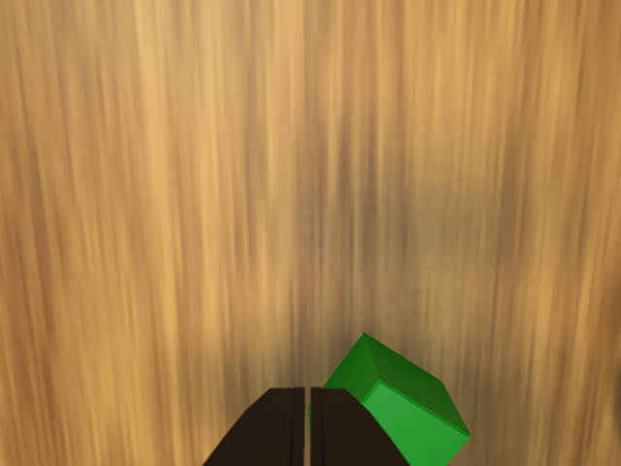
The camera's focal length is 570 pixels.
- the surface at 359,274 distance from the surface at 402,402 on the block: 0.05 meters.
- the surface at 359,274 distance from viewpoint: 0.2 meters.
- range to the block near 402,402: 0.18 meters.
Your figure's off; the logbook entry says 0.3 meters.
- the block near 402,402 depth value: 0.3 meters.
